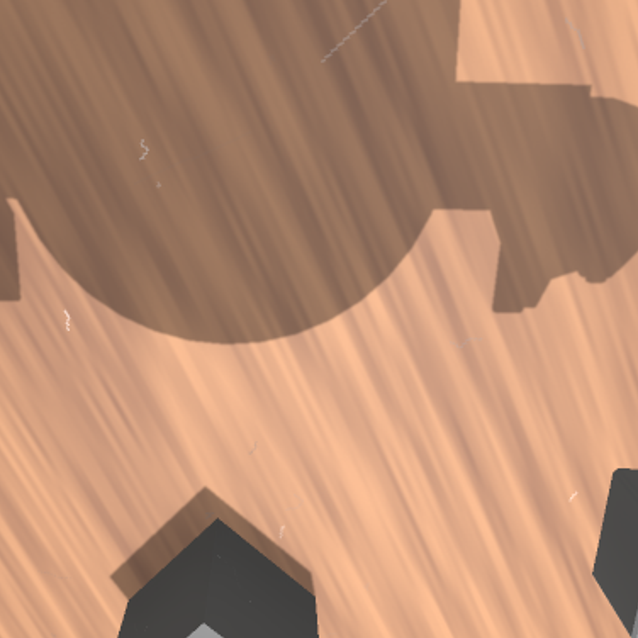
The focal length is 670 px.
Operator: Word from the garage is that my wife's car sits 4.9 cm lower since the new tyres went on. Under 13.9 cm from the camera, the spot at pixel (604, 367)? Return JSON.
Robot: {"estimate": false}
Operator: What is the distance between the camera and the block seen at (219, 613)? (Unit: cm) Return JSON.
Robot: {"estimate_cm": 15.8}
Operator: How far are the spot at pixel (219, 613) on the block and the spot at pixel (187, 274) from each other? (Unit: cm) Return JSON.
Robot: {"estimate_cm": 8}
